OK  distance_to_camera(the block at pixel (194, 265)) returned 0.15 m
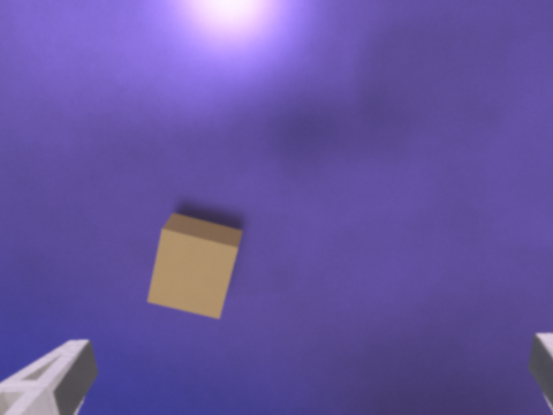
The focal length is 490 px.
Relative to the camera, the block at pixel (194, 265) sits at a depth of 0.15 m.
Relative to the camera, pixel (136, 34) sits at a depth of 0.14 m.
